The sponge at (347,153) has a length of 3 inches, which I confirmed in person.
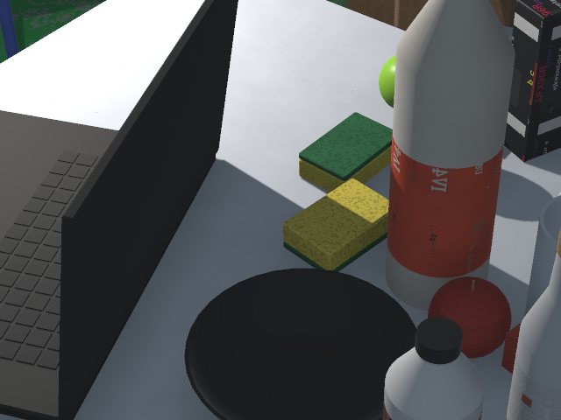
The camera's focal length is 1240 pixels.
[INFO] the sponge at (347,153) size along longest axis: 3 inches
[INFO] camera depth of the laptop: 28 inches
